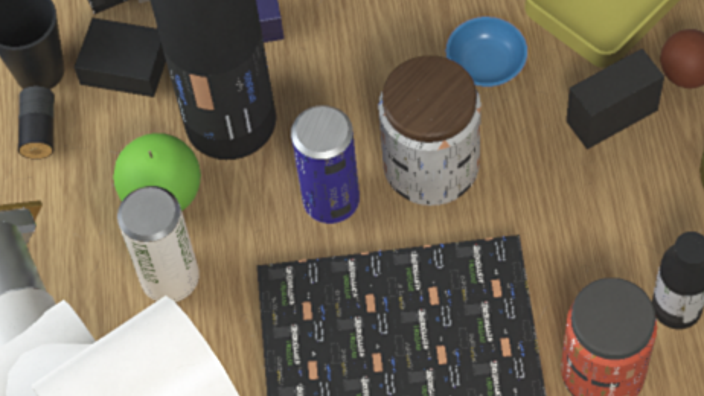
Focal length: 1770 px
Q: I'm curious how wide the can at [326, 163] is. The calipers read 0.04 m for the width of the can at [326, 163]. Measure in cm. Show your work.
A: True size = 4.0 cm, as given
So the width is 4.0 cm.
